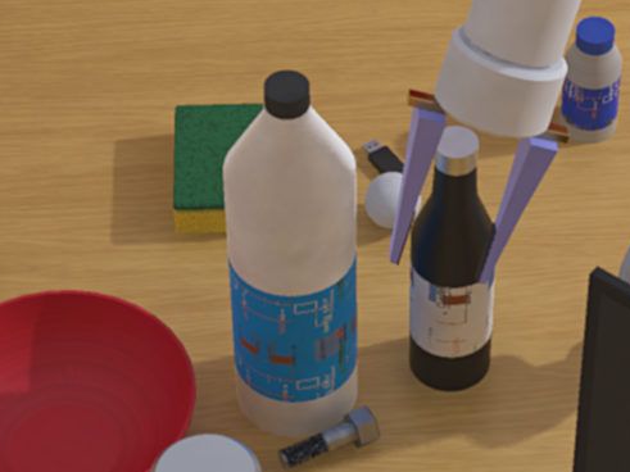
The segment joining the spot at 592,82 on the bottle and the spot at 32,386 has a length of 49cm.
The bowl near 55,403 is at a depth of 202cm.
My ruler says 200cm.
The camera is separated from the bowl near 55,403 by 200cm.
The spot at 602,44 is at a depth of 210cm.
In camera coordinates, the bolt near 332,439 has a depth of 196cm.
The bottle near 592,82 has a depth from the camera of 212cm.
